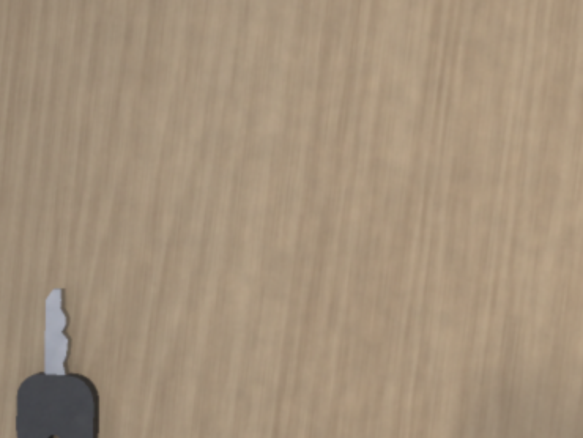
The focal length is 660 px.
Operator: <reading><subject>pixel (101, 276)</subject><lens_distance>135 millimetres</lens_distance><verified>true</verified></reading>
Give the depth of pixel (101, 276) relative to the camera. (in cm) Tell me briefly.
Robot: It's 13.5 centimetres away.
